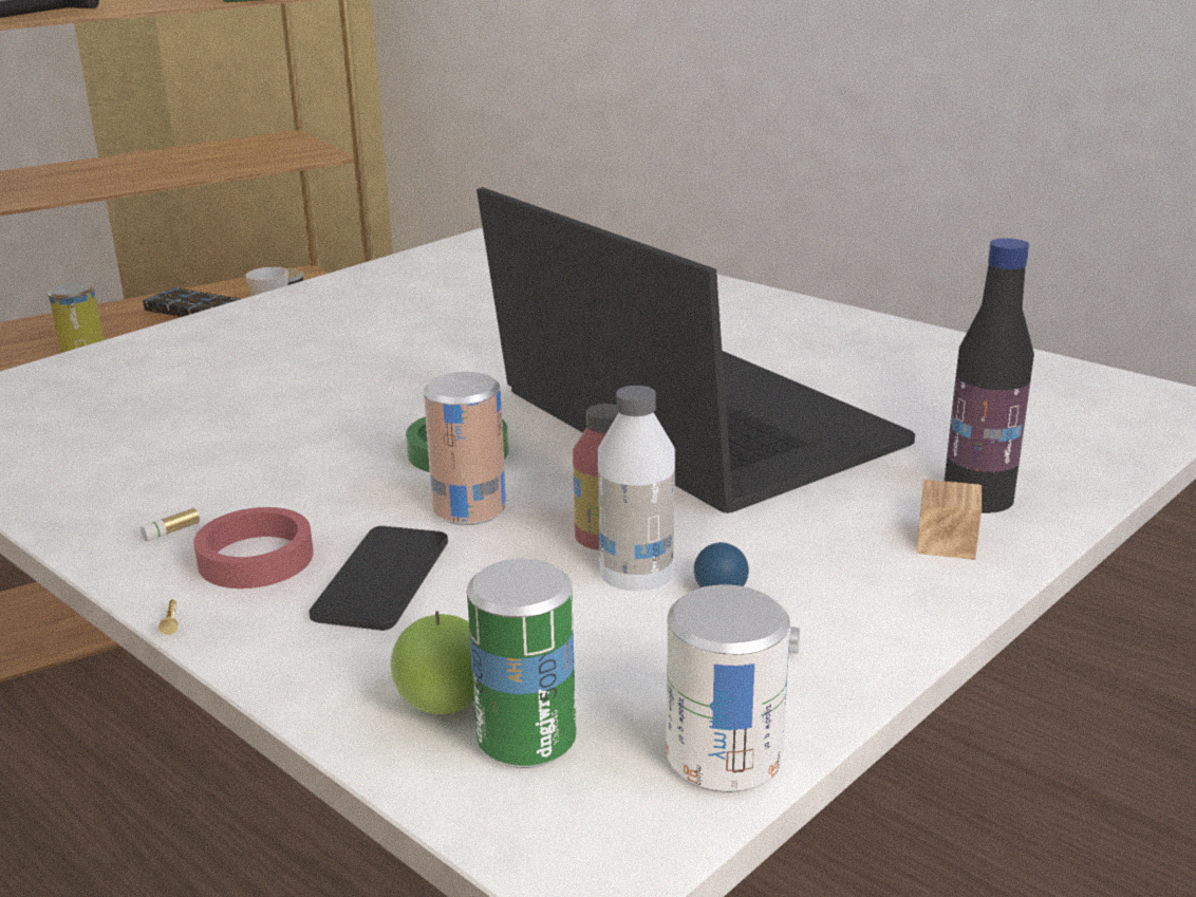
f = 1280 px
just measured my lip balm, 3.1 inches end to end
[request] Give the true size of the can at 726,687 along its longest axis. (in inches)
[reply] 5 inches, roughly.
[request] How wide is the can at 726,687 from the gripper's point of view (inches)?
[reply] Roughly 2.8 inches.
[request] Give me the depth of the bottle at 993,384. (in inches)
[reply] Roughly 41.5 inches from the viewpoint.
